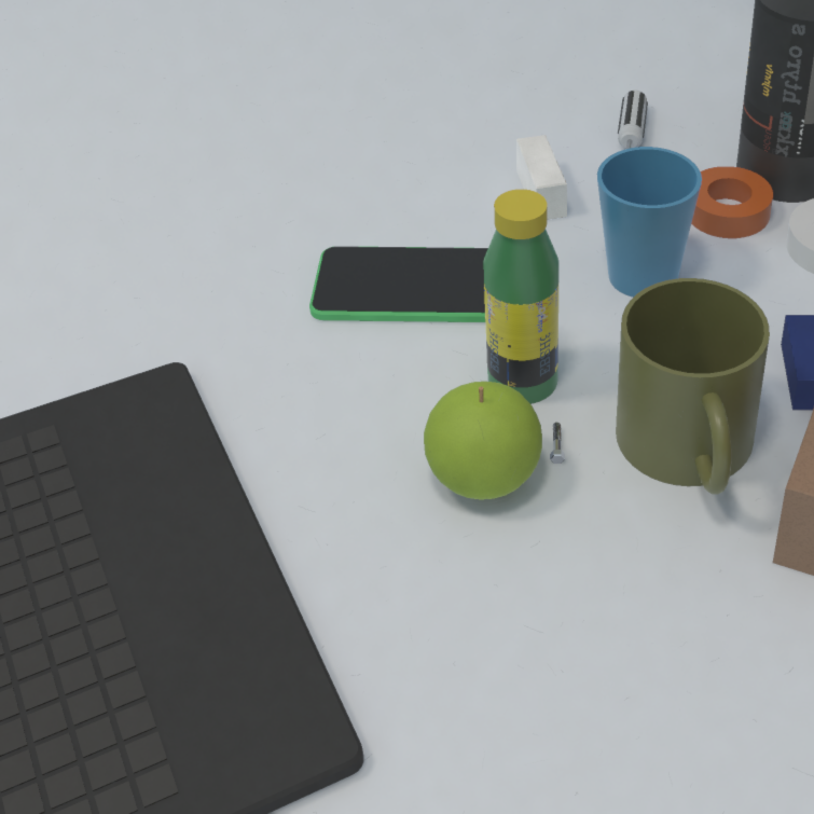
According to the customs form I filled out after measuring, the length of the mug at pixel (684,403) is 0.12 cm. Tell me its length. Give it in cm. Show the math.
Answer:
0.12 cm can't be right, so I'll go by the picture.
Depth ≈ 78.7 cm
Endpoints: (672, 484), (702, 280)
Apparent span = sqrt((702 - 672)^2 + (484 - 280)^2) = 206 px
Focal length ≈ 1360 px
Actual span = depth * apparent span / focal length = 78.7 * 206 / 1360 = 11.9 cm
